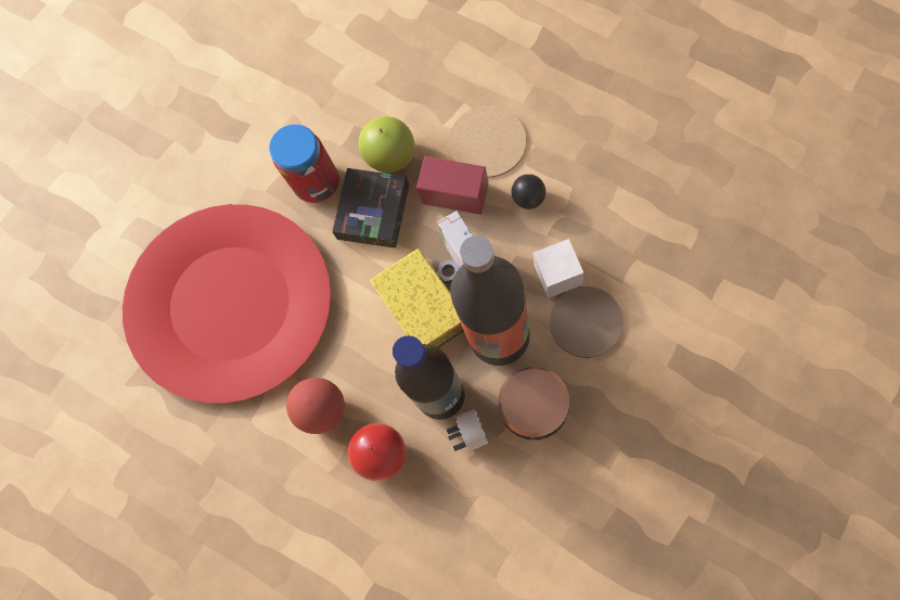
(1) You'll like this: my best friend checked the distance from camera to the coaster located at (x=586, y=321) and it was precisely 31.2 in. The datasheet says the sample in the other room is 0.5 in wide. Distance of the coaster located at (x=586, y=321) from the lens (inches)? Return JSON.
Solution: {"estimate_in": 31.2}
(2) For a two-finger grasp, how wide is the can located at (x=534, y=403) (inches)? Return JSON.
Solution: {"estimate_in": 2.5}
